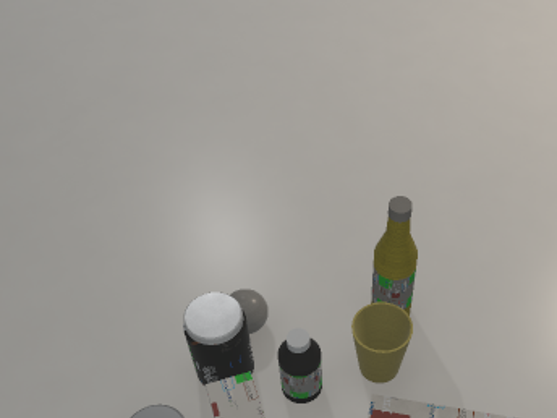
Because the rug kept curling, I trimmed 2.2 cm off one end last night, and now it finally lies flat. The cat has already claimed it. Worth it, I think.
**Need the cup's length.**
11.1 cm

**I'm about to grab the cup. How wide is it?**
7.6 cm

